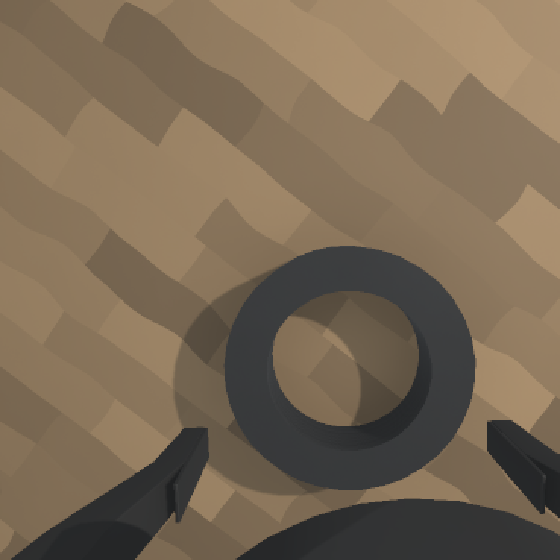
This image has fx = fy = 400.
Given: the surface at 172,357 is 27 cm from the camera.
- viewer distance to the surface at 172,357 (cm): 27
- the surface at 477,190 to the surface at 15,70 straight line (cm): 30
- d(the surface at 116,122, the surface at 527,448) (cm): 27
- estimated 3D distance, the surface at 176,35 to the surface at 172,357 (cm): 20
